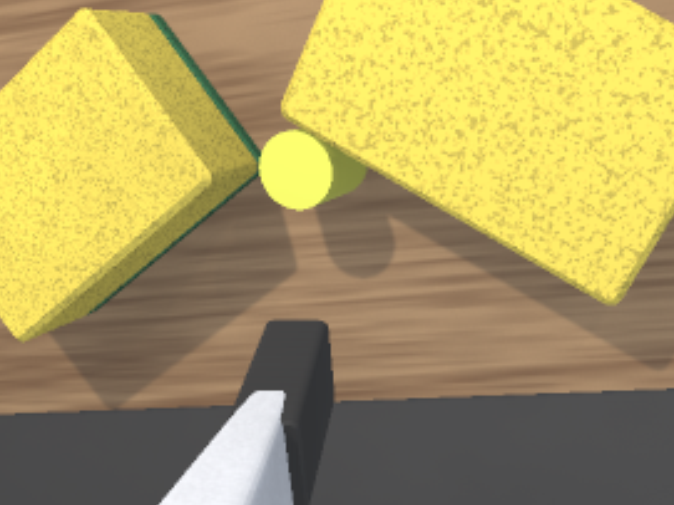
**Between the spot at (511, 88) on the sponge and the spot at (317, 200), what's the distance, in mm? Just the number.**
68

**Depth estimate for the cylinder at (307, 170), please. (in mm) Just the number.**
272

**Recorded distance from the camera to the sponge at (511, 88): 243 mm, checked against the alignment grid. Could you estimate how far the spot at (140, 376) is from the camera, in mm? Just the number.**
351

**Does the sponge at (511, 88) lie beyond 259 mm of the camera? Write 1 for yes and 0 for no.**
0

